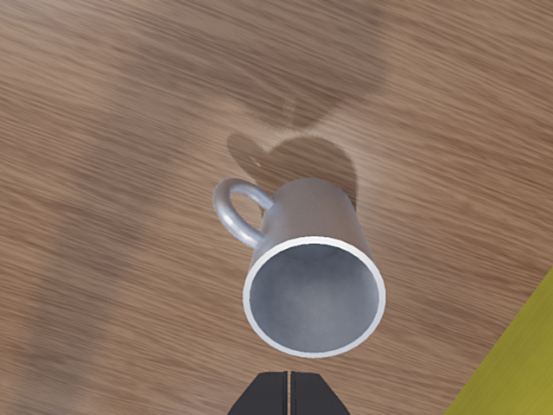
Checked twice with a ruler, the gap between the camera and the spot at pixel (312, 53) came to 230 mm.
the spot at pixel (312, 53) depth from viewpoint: 230 mm
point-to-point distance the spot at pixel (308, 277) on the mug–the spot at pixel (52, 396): 292 mm
